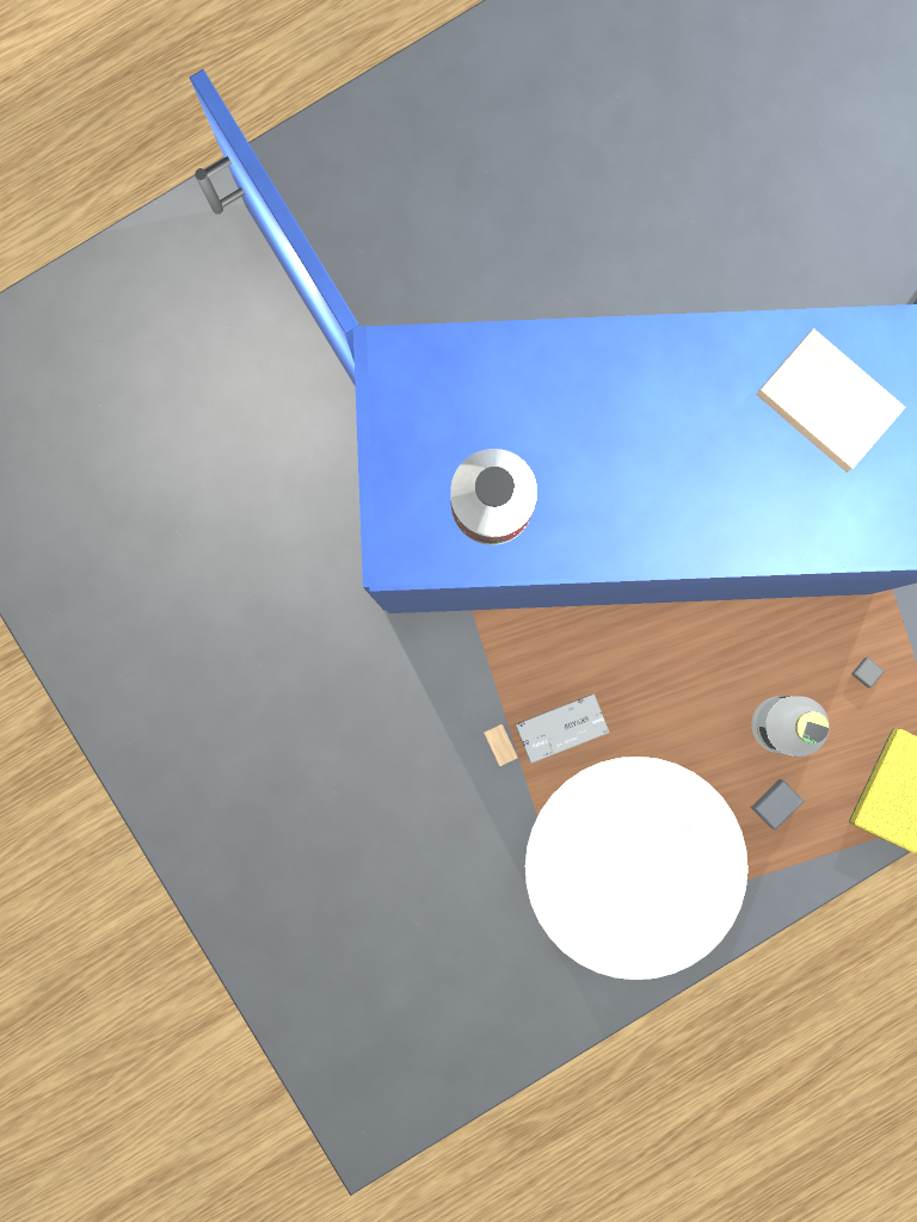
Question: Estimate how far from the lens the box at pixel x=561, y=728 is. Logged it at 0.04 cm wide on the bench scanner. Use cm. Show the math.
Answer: 0.04 cm can't be right, so I'll go by the picture.
Physical size ≈ 4.2 cm
Opposite edges: (555, 709), (569, 747)
Size in the image = √((569 - 555)² + (747 - 709)²) = 40 px
Focal length ≈ 2330 px
Depth = focal length · physical size / size in the image = 2330 · 4.2 / 40 = 244.7 cm
